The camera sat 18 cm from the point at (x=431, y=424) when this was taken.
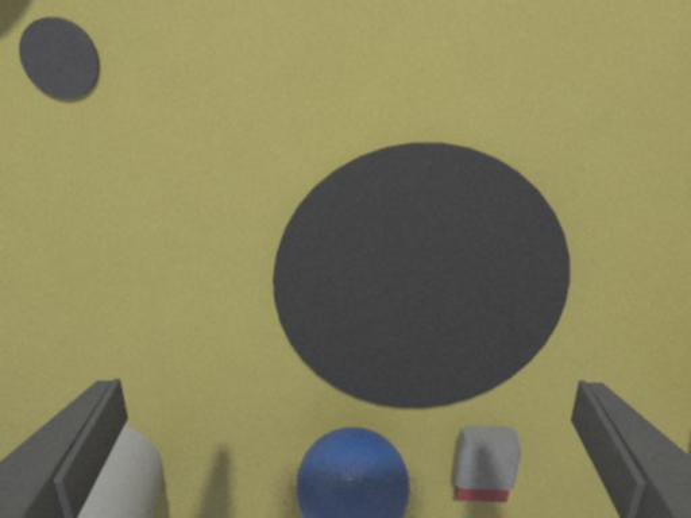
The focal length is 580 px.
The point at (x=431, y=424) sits 18 cm from the camera.
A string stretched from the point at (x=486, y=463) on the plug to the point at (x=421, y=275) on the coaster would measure 6.4 cm.
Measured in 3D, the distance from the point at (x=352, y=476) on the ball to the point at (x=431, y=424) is 3.6 cm.
